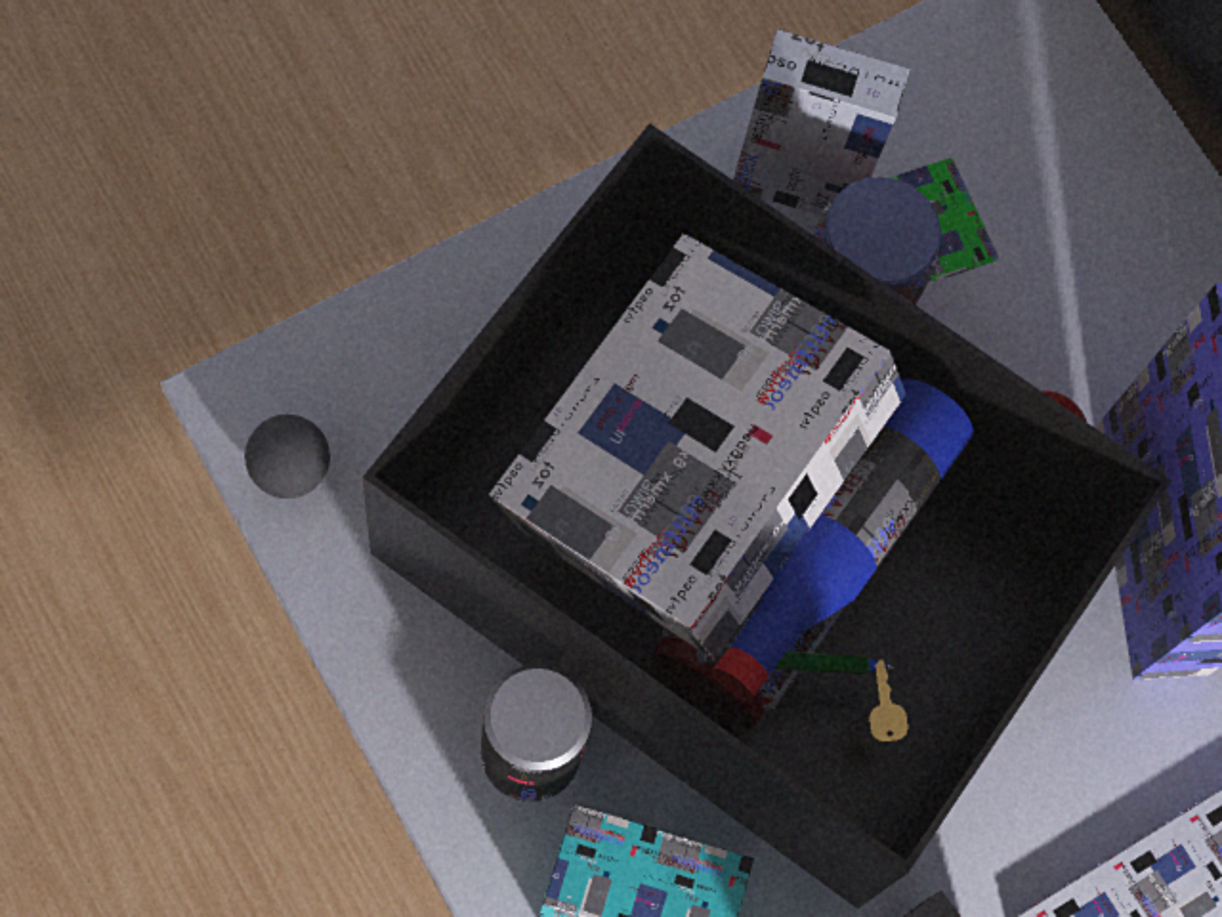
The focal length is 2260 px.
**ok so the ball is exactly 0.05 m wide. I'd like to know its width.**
0.05 m

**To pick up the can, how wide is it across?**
0.06 m

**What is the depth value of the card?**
1.51 m.

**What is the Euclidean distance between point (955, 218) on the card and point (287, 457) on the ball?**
It comes to 0.48 m.

